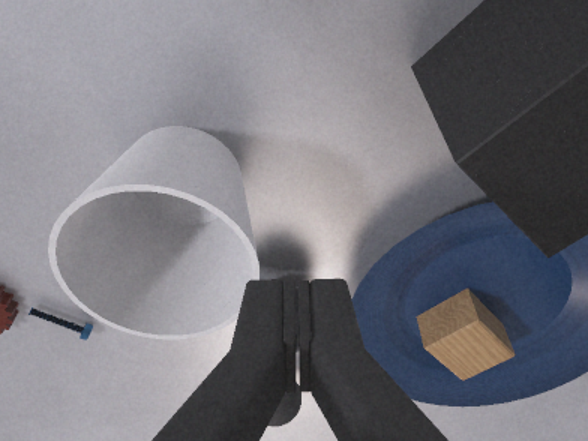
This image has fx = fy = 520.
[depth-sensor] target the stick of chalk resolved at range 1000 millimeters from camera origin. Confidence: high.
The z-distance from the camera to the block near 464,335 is 321 millimeters.
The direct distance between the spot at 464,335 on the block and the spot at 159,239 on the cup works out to 193 millimeters.
